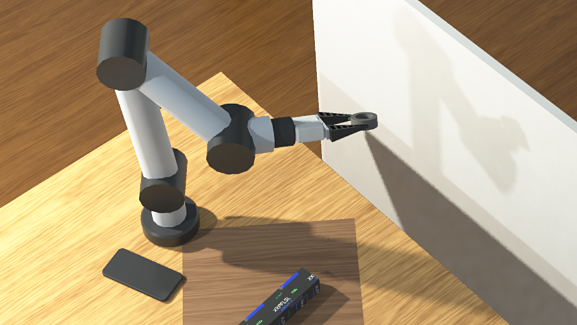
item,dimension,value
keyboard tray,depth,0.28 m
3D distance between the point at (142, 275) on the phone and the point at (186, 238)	0.11 m
